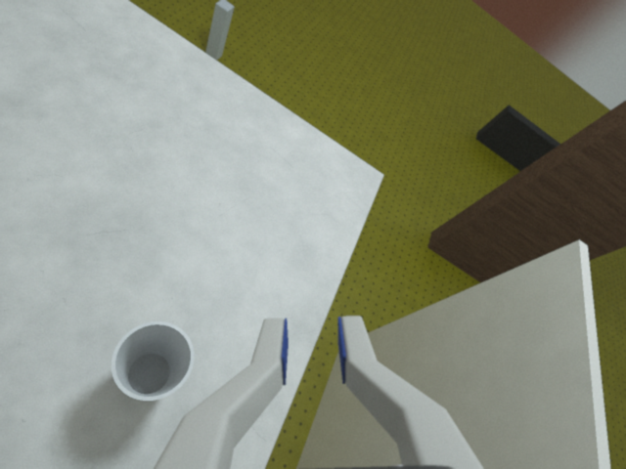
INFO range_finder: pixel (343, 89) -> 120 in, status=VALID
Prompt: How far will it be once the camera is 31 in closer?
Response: 89 in

